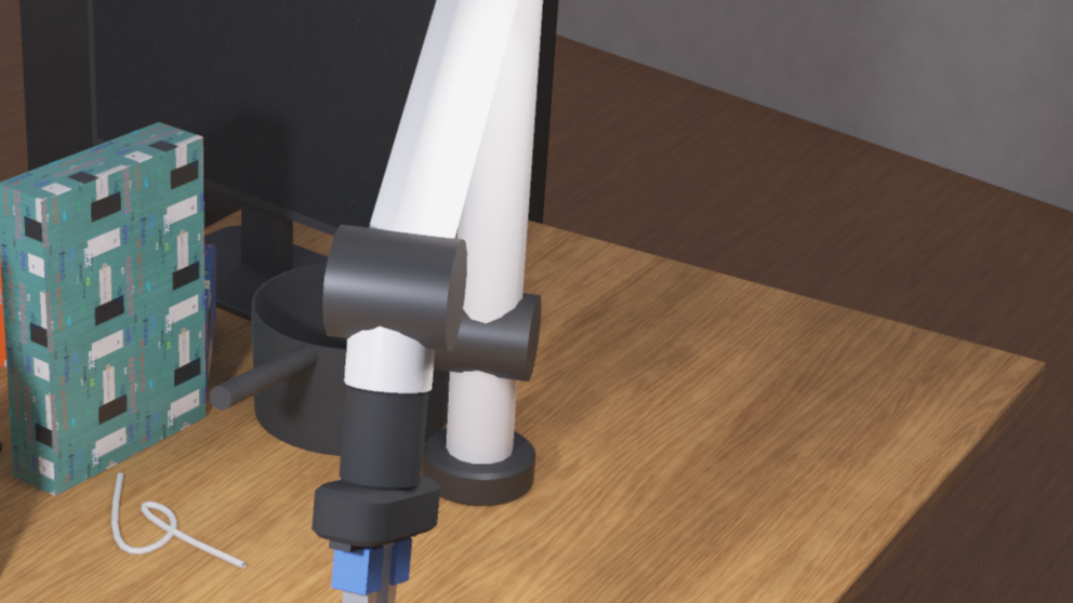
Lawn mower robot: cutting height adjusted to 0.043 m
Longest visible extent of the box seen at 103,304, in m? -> 0.3 m.
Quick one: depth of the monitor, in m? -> 2.4 m.
